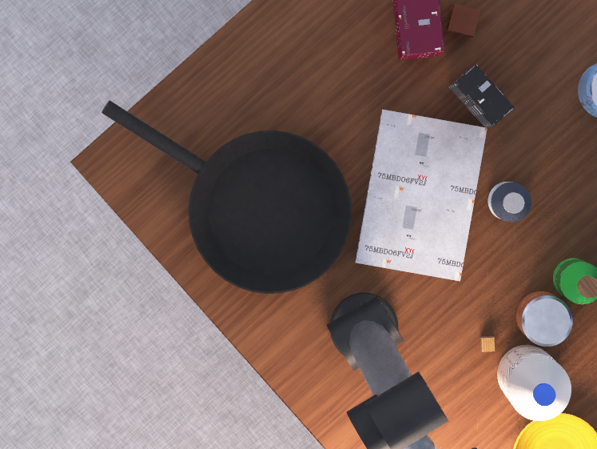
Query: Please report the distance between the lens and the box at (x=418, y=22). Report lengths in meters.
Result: 3.54 m
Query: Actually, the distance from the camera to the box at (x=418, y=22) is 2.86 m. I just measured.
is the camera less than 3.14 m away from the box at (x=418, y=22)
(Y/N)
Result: Y
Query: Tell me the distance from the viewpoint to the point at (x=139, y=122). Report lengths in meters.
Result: 2.96 m
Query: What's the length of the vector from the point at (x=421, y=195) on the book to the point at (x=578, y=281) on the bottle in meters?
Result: 0.25 m
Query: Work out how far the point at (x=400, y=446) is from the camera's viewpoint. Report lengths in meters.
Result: 2.67 m
